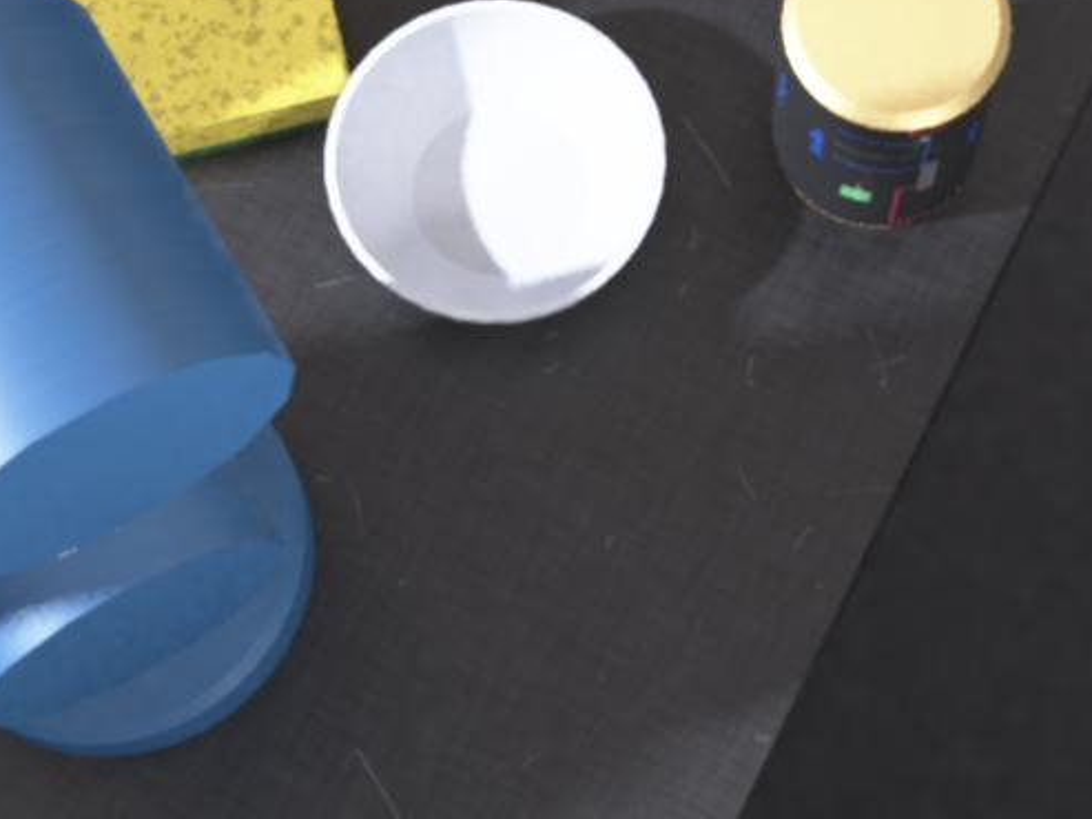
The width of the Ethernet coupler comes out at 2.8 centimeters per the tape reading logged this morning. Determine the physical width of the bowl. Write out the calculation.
Depth ≈ 103.8 cm
Endpoints: (326, 161), (663, 161)
Apparent span = 663 − 326 = 337 px
Focal length ≈ 3000 px
Actual span = depth × apparent span ÷ focal length = 103.8 × 337 ÷ 3000 = 11.7 cm
